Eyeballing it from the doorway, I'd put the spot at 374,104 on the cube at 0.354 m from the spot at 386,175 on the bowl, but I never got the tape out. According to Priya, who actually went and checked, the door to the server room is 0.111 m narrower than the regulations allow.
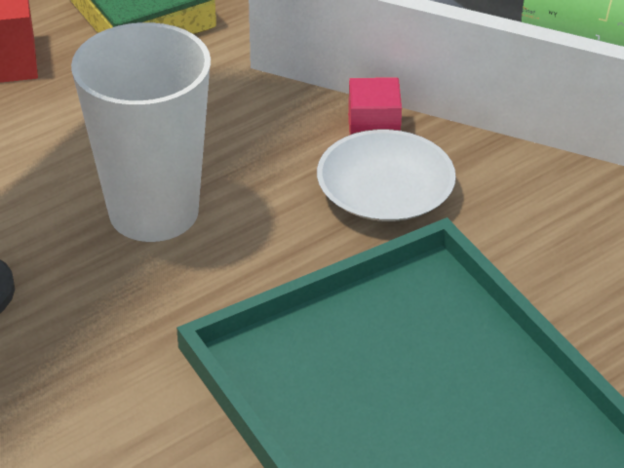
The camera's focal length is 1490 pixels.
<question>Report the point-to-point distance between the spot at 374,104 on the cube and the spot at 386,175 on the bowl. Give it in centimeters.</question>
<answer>4.3cm.</answer>
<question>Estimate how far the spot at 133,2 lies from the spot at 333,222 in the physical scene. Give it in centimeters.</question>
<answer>22.4cm.</answer>
